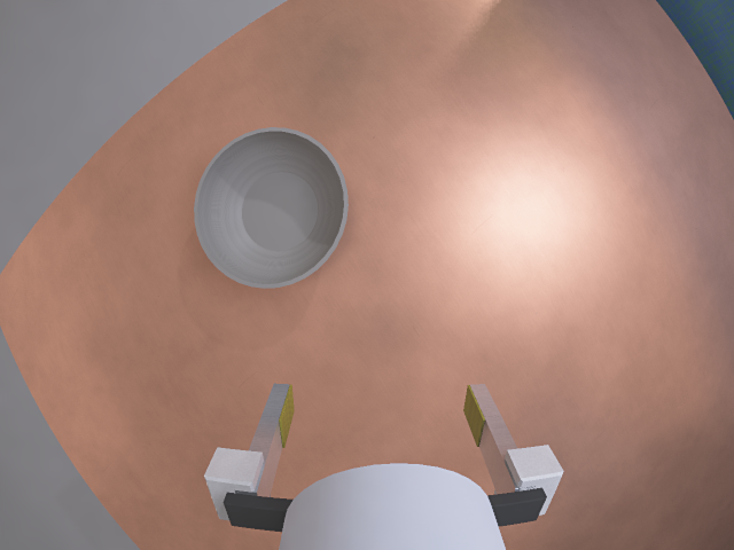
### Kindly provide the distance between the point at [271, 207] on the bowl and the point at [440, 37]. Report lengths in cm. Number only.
20.7

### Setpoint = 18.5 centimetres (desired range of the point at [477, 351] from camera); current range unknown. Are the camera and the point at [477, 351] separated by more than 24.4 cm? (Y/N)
Y.

